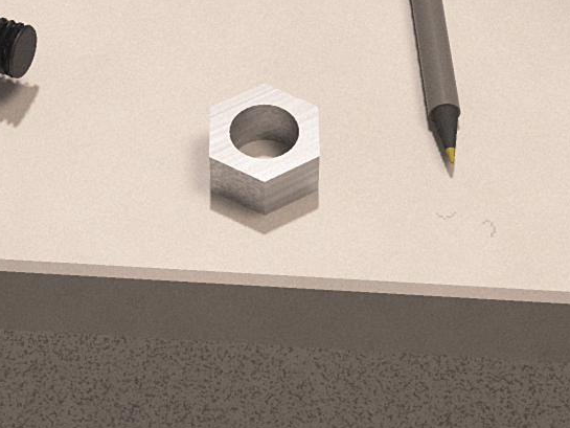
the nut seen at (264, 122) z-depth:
37 cm.
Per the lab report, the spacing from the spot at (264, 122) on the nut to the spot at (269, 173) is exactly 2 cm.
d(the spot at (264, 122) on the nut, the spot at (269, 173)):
2 cm.
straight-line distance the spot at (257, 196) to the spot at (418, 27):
6 cm.
